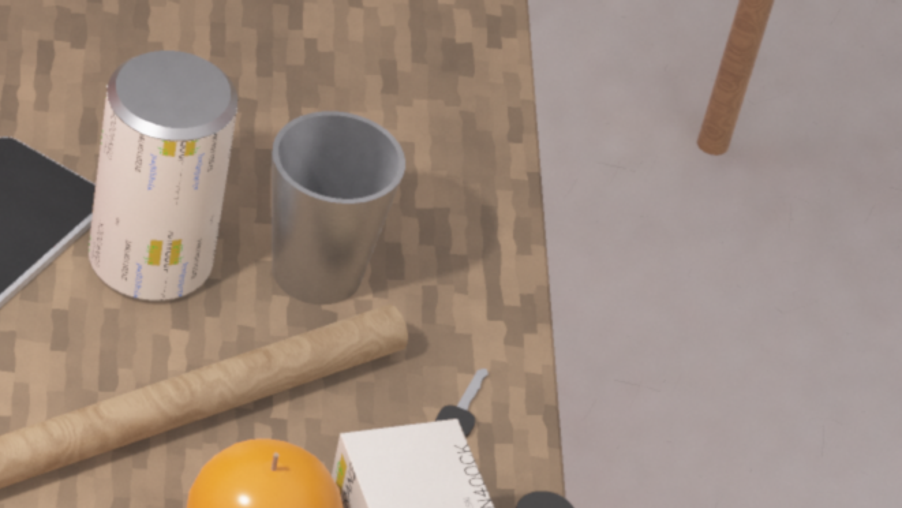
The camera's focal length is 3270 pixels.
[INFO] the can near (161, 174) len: 0.4 ft
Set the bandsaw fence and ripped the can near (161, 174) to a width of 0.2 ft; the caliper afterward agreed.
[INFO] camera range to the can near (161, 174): 5.1 ft
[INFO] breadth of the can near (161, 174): 0.2 ft
